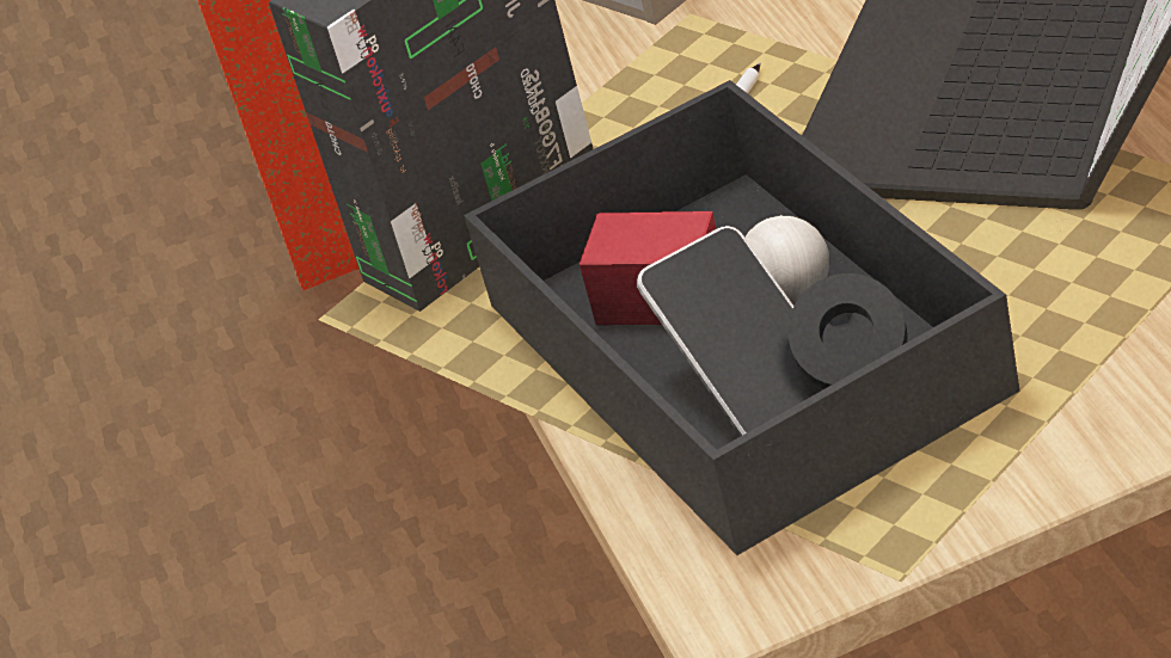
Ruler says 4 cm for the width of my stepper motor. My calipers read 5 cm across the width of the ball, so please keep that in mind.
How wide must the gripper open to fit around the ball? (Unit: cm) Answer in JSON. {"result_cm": 5}
